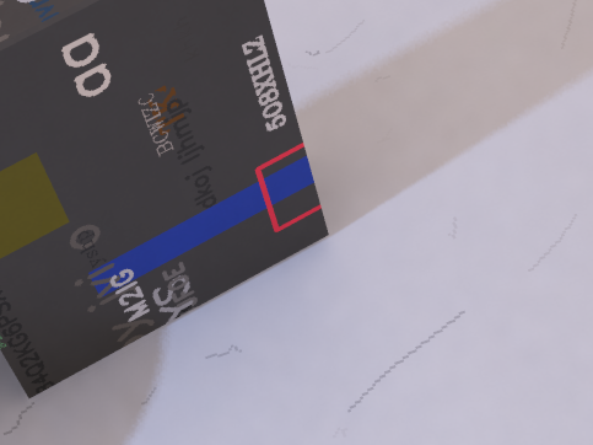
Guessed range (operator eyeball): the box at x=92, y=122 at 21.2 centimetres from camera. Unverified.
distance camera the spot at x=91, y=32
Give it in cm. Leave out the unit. 25.6
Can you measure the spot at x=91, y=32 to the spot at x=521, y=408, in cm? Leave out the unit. 10.9
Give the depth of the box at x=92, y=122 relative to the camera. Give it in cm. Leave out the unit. 26.9
